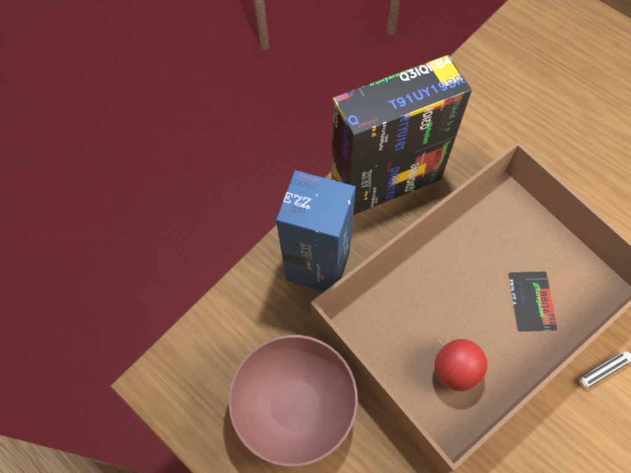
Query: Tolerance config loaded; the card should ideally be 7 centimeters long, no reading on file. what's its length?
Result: 8.4 centimeters
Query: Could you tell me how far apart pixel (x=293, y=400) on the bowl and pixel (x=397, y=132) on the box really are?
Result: 37 centimeters
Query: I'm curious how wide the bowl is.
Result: 15.8 centimeters
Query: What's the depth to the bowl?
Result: 82.1 centimeters
